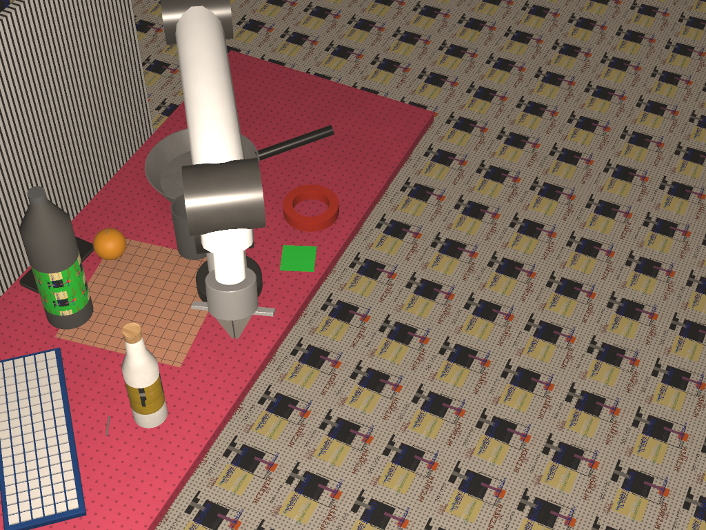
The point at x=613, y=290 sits 3.25 m from the camera.
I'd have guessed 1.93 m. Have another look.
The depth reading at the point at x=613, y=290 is 3.25 m.
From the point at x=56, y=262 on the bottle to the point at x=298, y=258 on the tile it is 0.48 m.
